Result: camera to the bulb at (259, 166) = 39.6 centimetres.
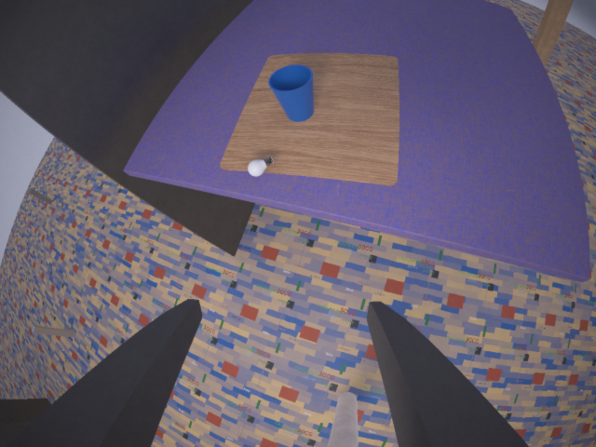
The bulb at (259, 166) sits 39.6 centimetres from the camera.
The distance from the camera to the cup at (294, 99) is 38.1 centimetres.
